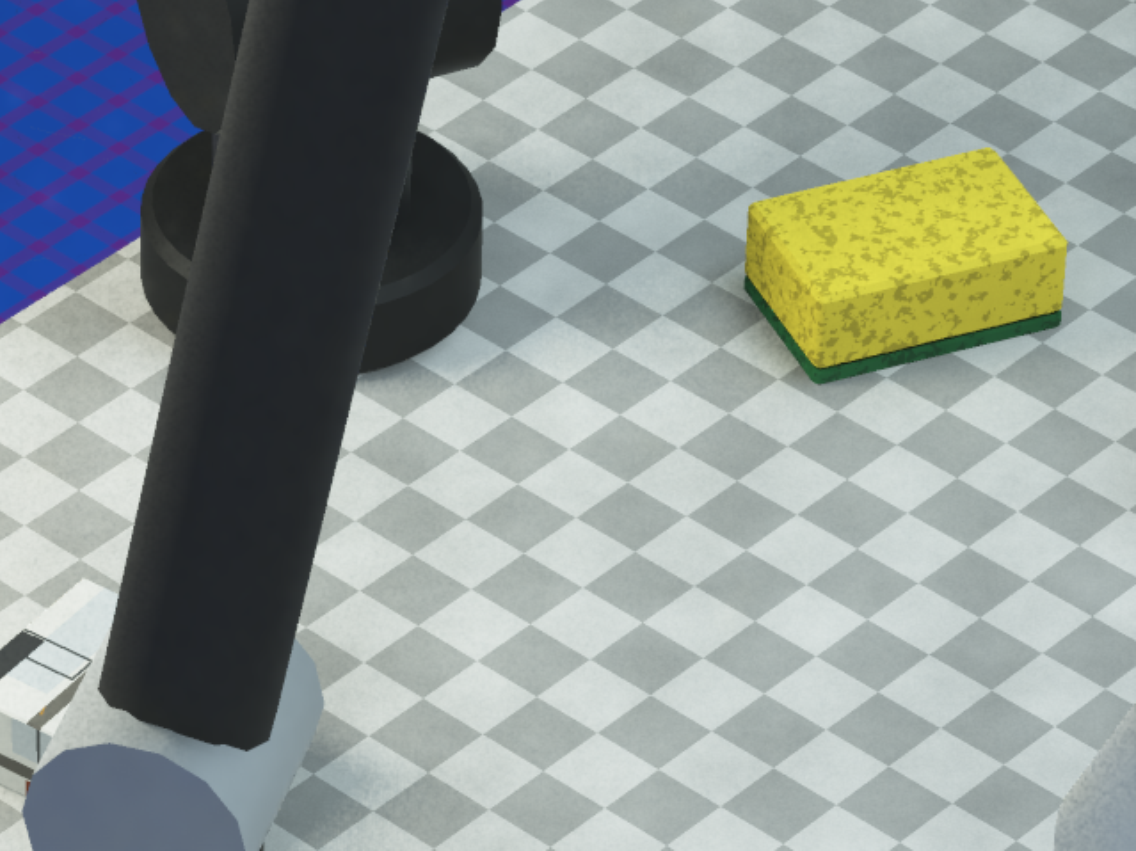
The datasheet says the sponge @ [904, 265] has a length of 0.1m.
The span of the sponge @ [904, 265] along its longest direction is 0.1m.
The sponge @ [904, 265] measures 0.06m across.
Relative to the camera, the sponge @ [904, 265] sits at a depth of 2.47m.
